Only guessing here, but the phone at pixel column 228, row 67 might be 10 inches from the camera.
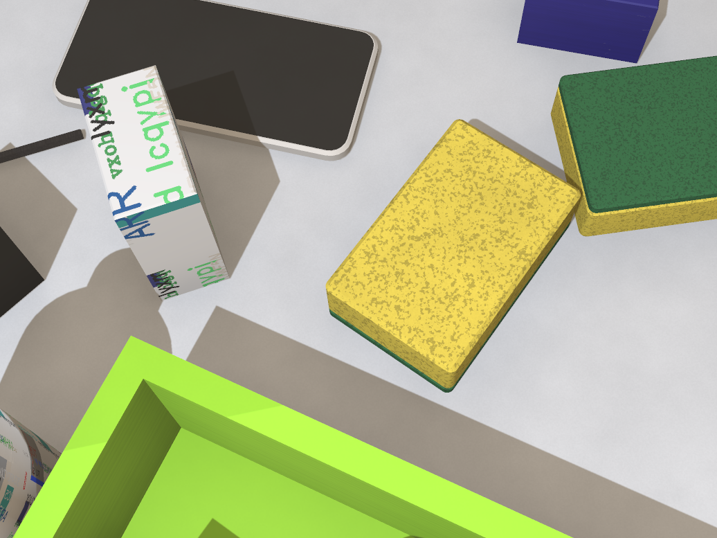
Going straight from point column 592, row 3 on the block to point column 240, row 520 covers 10.8 inches.
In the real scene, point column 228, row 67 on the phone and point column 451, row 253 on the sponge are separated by 6 inches, point to point.
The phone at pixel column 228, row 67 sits 19.4 inches from the camera.
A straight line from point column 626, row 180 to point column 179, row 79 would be 8.4 inches long.
